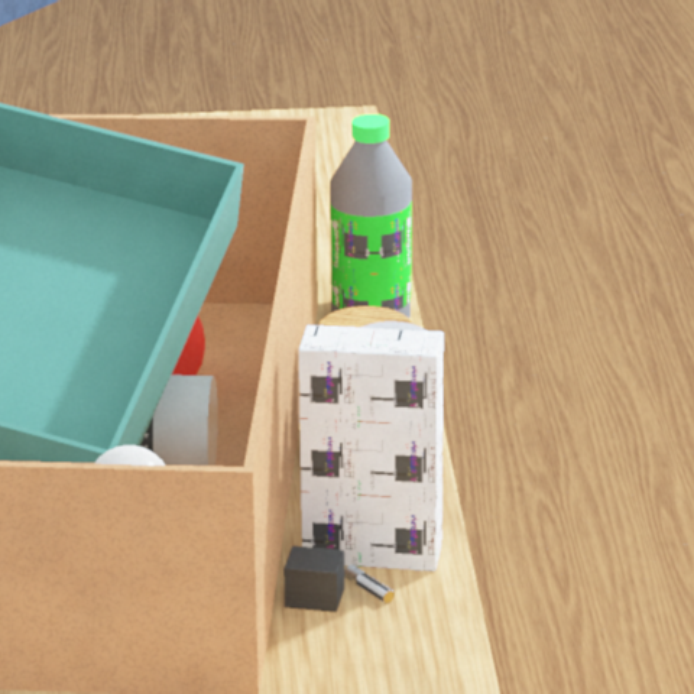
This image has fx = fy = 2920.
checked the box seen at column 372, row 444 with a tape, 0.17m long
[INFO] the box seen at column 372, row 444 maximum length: 0.17m
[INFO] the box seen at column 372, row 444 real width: 0.1m
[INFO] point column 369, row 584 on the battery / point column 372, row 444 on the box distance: 0.1m
